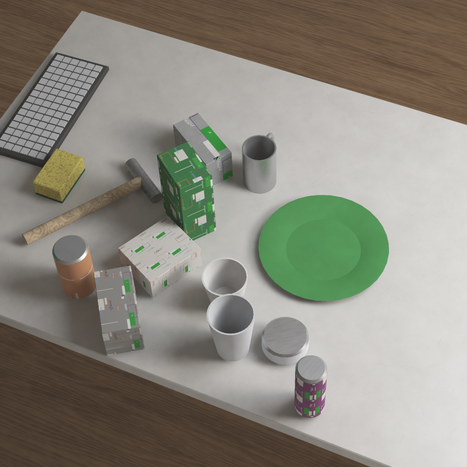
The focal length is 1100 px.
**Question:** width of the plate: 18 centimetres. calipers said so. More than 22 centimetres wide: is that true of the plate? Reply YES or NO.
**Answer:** NO.

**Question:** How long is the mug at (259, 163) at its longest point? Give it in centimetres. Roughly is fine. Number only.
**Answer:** 9

